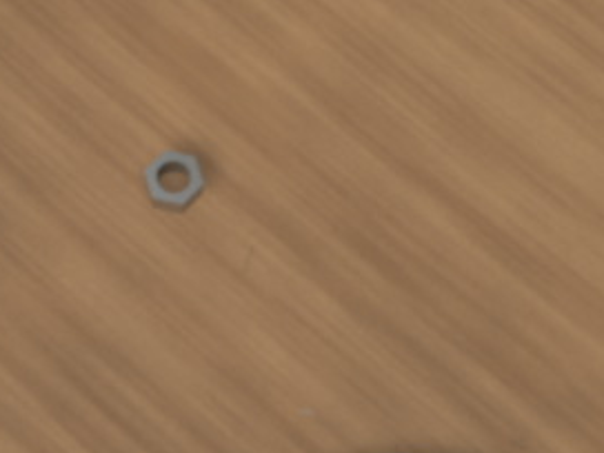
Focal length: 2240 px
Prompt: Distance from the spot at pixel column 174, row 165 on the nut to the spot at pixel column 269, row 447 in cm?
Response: about 5.5 cm

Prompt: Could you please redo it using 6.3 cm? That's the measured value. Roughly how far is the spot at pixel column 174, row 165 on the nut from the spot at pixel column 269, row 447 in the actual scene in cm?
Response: 6.3 cm

